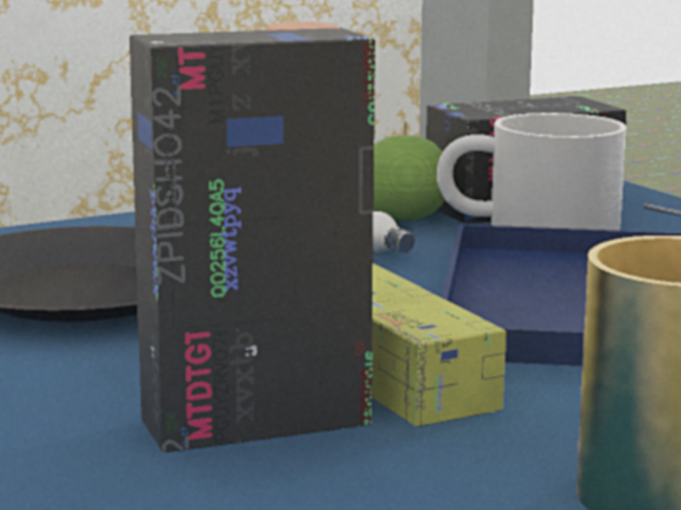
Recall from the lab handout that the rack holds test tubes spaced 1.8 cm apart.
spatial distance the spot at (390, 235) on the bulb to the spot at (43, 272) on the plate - 20.9 cm
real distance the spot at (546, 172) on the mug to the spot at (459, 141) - 6.7 cm
